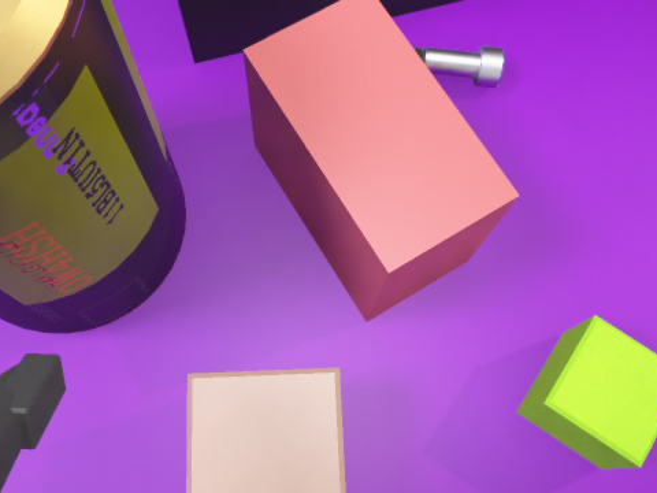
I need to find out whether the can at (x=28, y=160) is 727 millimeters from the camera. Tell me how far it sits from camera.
Approx. 118 millimeters
